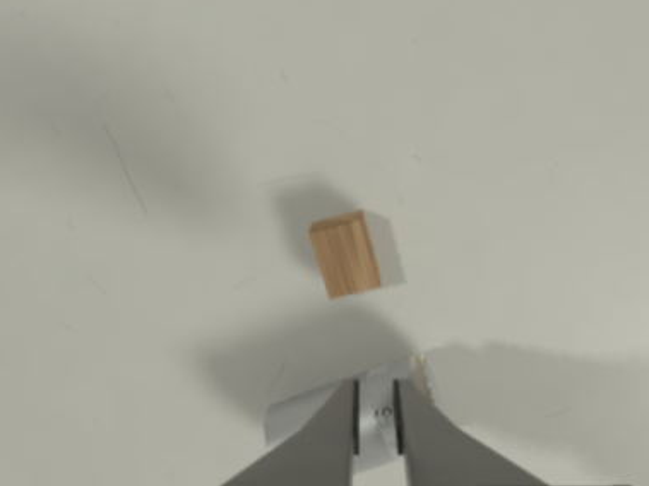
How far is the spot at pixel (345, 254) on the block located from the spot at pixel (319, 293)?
1 inch
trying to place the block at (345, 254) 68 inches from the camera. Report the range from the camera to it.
6.9 inches
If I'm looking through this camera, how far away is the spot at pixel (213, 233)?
7.6 inches
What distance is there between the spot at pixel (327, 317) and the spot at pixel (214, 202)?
2.3 inches
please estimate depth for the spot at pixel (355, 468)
7 inches
